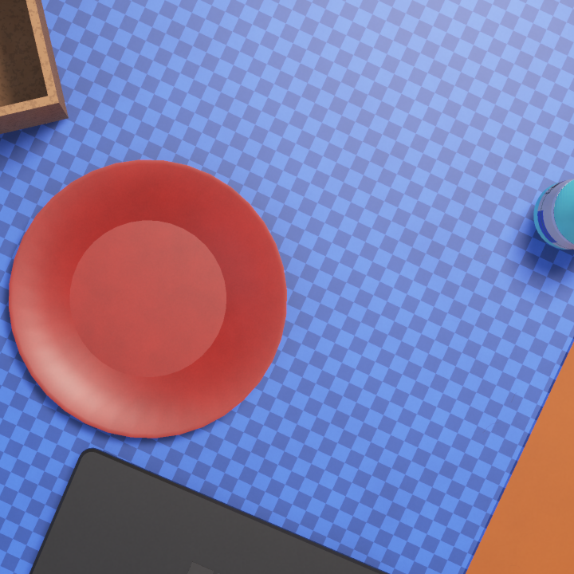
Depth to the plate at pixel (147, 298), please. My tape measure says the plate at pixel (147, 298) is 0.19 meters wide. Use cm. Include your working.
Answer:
True span: about 19.0 cm (your figure)
Edge pixels: (16, 342), (279, 255)
Apparent span = sqrt((279 - 16)^2 + (342 - 255)^2) = 277 px
Focal length: about 1990 px
Depth = focal length * true span / apparent span = 1990 * 19.0 / 277 = 136.5 cm
